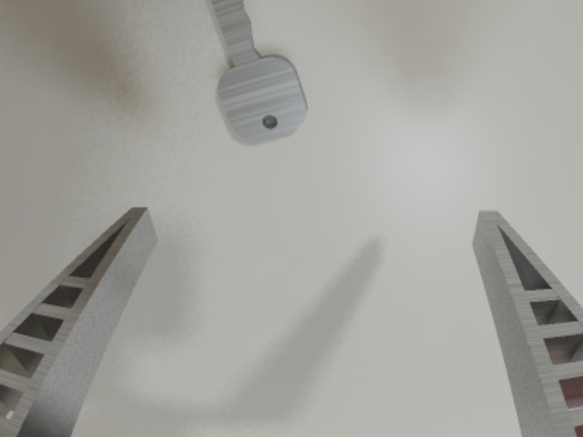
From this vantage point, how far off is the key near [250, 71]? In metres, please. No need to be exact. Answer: 0.1 meters
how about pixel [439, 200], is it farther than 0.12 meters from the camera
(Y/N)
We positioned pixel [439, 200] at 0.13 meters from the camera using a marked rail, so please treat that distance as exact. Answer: Y
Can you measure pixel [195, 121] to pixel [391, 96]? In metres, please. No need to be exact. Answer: 0.06 meters
